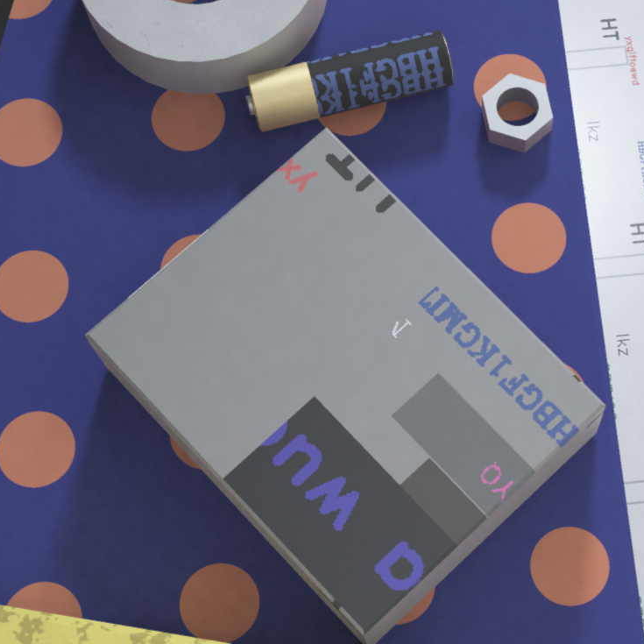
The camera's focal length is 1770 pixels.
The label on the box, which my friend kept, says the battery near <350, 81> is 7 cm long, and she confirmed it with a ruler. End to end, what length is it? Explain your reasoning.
Real size ≈ 7.0 cm (from the question)
No estimate is needed, so the answer is 7.0 cm.
